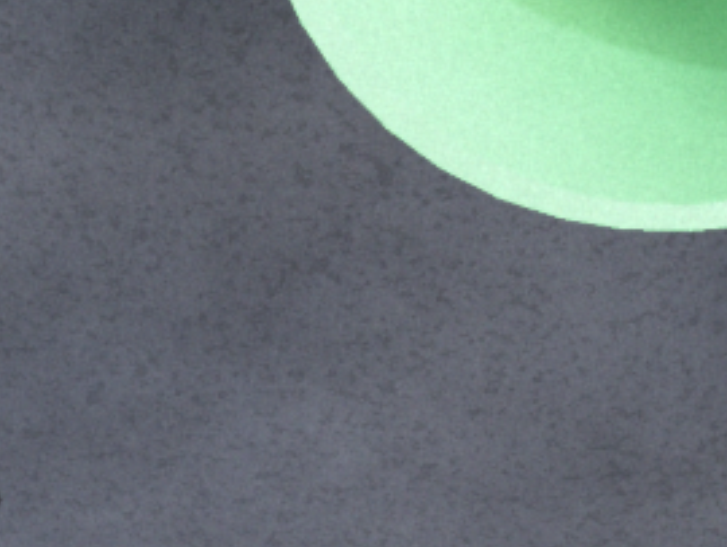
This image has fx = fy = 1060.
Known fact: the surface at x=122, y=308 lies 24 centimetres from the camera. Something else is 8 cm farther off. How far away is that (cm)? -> Going by the figure you gave, it's 32 cm.
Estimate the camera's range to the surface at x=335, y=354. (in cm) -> Measured from the camera, the surface at x=335, y=354 is 24.4 cm away.
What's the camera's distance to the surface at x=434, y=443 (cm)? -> Measured from the camera, the surface at x=434, y=443 is 26 cm away.
